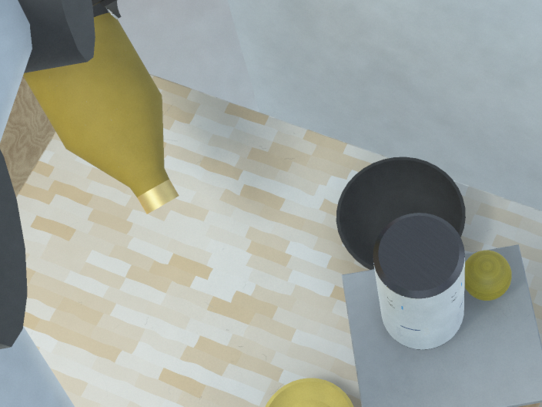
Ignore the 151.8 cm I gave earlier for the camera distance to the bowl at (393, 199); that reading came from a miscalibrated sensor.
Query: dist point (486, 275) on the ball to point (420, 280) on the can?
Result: The Euclidean distance from point (486, 275) on the ball to point (420, 280) on the can measures 10.4 cm.
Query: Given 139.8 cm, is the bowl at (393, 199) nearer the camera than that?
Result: Yes.
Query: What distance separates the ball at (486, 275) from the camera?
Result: The distance between the lens and the ball at (486, 275) is 97.4 cm.
